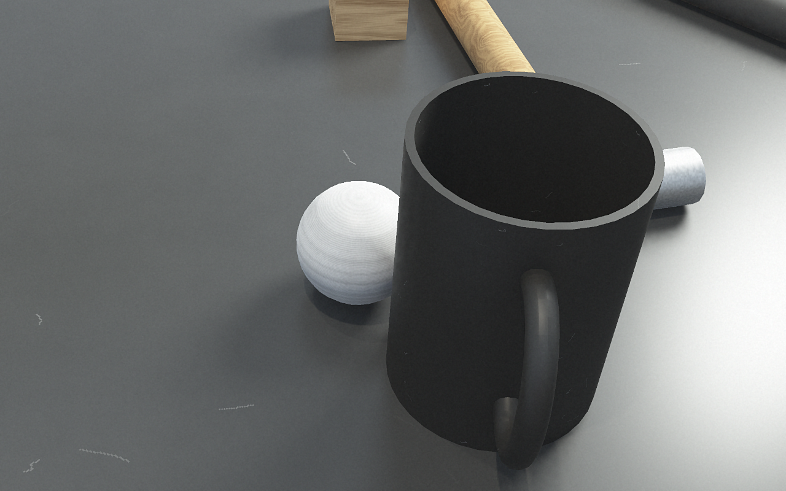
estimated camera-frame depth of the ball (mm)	367
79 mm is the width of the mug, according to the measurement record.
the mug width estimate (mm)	79
